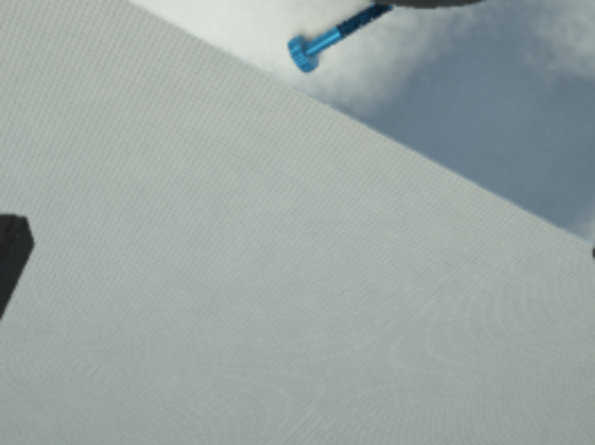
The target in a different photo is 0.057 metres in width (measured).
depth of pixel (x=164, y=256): 1.304 metres
